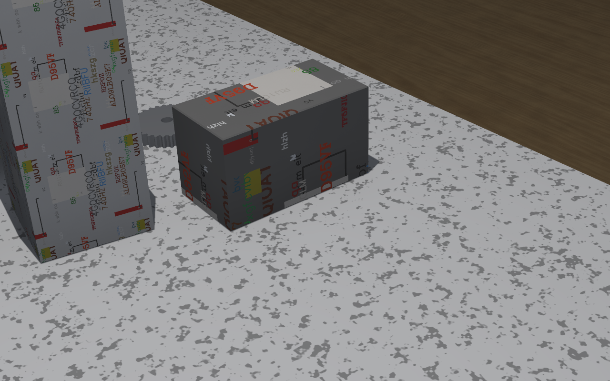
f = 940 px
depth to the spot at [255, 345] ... 51.5 centimetres.
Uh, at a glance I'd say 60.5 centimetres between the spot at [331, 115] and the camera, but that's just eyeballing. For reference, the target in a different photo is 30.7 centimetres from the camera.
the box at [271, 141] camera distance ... 60 centimetres.
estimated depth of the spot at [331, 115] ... 62.3 centimetres.
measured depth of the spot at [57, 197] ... 57.1 centimetres.
